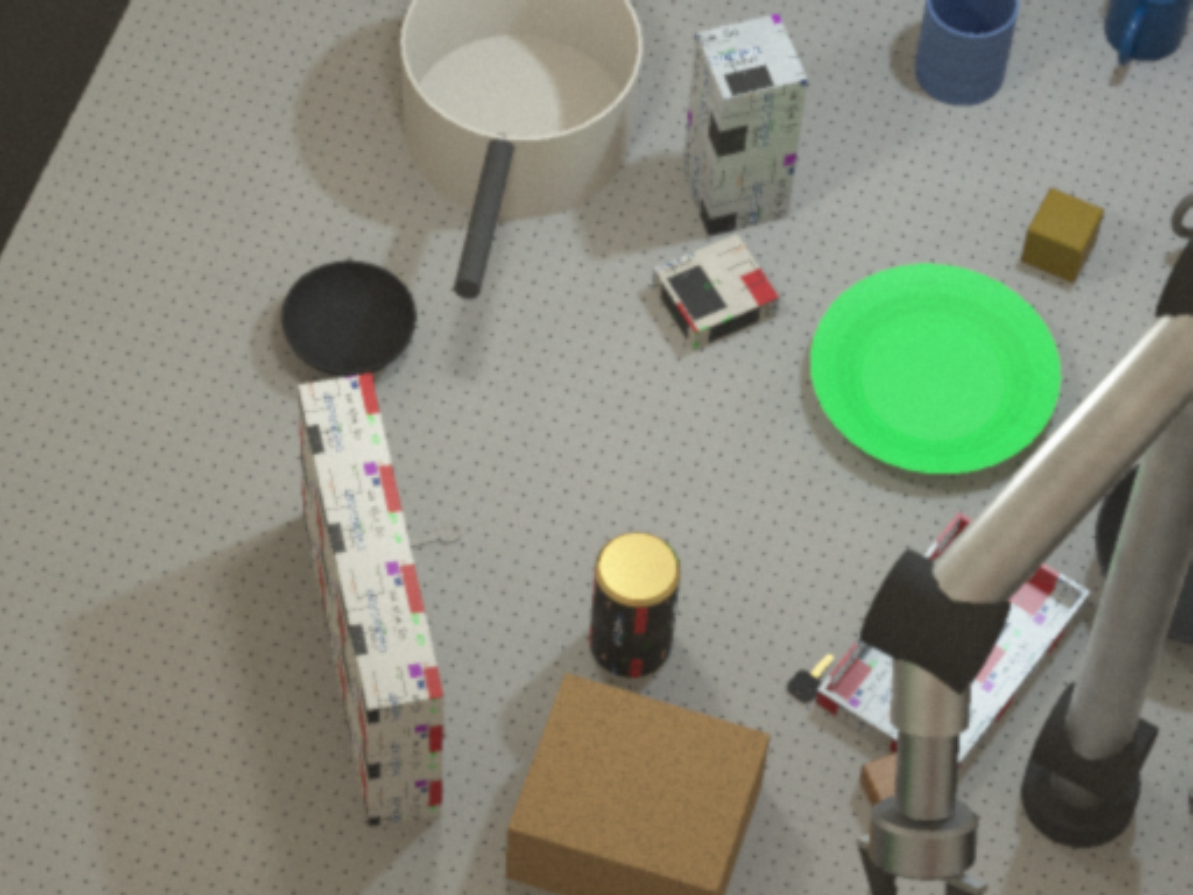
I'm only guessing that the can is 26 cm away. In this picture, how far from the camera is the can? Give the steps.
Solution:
Real size ≈ 6.5 cm
Endpoints: (591, 601), (675, 608)
Size in pixels = √((675 - 591)² + (608 - 601)²) = 84 px
Focal length ≈ 4100 px
Depth = focal length × real size / size in pixels = 4100 × 6.5 / 84 = 317.3 cm
